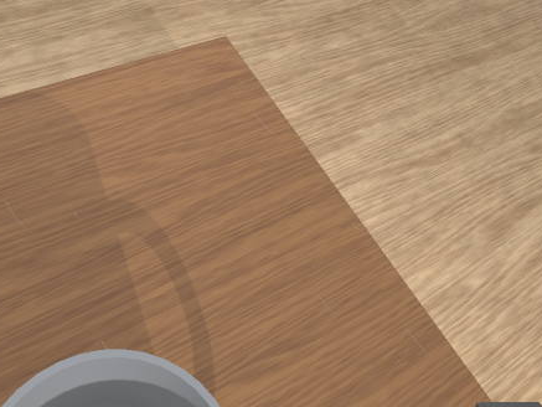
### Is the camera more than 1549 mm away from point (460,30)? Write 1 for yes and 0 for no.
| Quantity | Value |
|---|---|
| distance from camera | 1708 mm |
1

